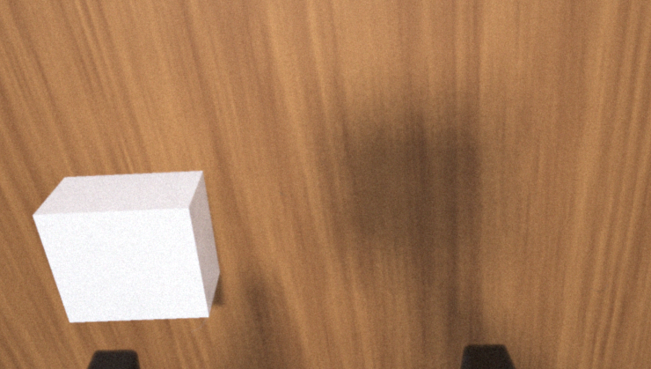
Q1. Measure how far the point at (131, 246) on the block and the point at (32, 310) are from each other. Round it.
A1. Approx. 0.09 m.

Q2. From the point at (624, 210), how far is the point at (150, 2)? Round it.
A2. Approx. 0.21 m.

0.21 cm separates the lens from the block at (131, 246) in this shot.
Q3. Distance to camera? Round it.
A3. Roughly 0.21 m. The 0.21 cm figure must have the wrong number or unit.

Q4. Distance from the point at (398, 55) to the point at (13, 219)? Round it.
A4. Approx. 0.18 m.

